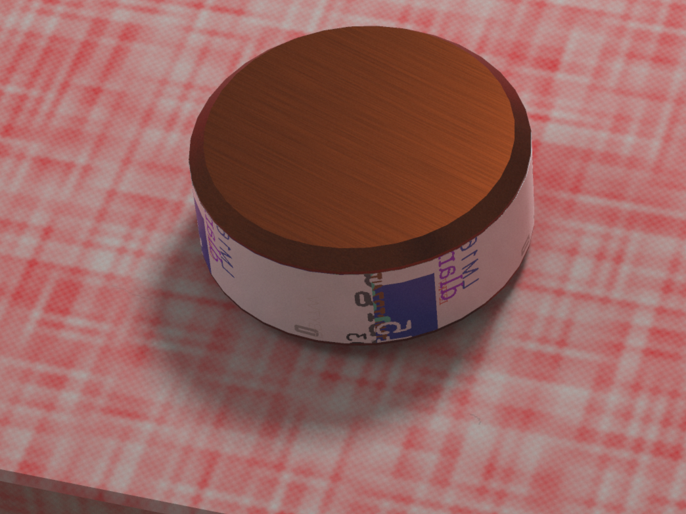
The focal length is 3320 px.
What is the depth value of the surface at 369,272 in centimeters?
79.3 cm
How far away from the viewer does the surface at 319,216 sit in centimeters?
80 cm
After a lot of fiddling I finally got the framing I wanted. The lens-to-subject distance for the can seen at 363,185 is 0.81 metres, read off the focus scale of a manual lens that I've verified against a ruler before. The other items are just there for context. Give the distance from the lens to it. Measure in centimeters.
81 cm
